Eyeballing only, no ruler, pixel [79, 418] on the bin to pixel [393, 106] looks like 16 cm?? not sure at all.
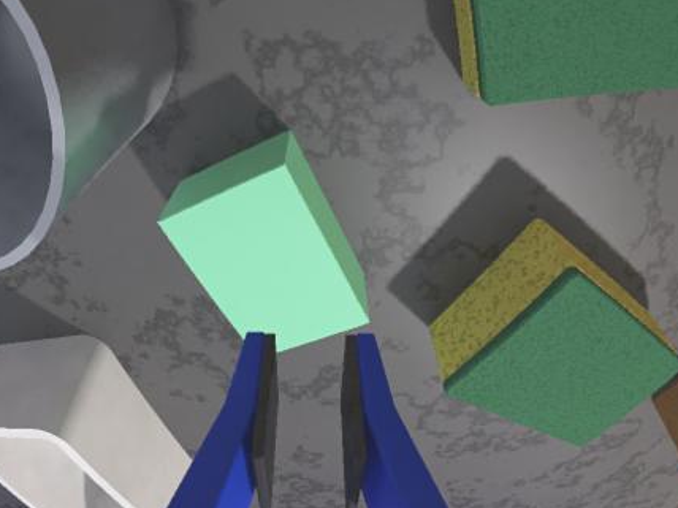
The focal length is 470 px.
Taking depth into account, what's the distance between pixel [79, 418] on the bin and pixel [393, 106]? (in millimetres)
About 189 mm
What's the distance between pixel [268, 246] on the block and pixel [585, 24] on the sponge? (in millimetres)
About 124 mm
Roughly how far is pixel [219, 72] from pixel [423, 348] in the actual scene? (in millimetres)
About 157 mm
